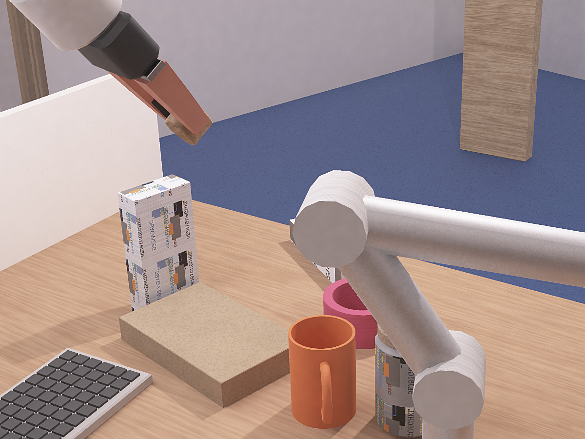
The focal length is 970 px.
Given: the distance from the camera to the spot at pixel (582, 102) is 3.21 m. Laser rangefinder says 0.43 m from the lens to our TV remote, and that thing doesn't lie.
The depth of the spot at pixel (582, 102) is 3.21 m.
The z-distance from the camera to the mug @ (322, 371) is 0.77 m.
